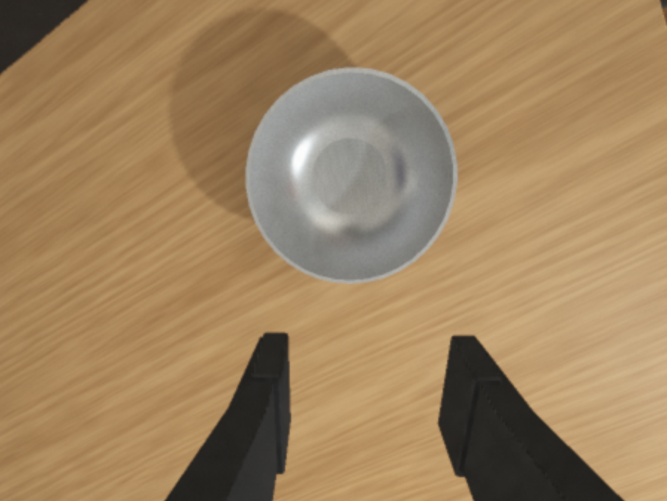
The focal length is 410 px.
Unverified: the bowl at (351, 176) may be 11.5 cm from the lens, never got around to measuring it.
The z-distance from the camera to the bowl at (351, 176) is 35.3 cm.
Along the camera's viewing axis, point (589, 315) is 38.9 cm out.
